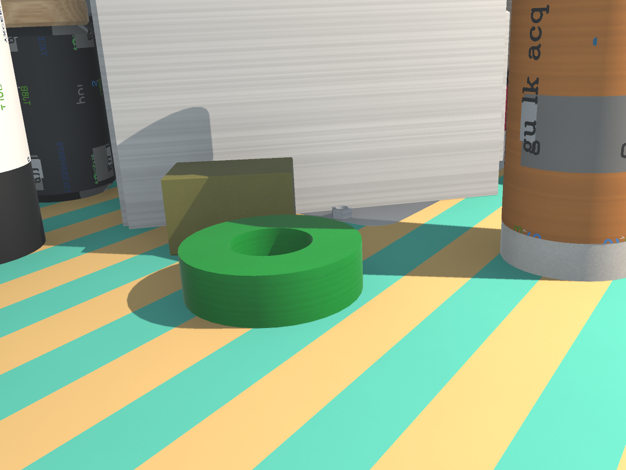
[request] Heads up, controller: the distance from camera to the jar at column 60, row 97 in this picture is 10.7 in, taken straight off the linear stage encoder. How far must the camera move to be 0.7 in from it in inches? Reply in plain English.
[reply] That comes to 10 in.
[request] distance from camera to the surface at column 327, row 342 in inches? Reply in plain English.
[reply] Along the camera's viewing axis, the surface at column 327, row 342 is 5.9 in out.
